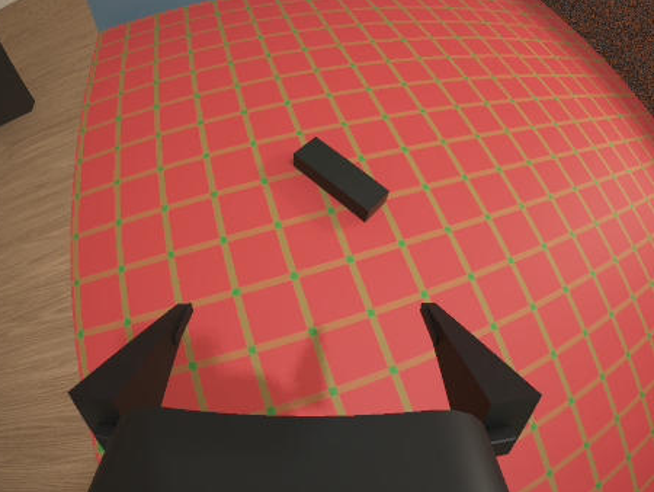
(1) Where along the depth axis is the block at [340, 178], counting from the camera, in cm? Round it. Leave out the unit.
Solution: 35
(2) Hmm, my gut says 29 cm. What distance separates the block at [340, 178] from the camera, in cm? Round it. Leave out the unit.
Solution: 35
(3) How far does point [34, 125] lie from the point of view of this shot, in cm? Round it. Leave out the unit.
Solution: 160
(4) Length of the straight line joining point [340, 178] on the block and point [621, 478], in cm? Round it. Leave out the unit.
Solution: 46
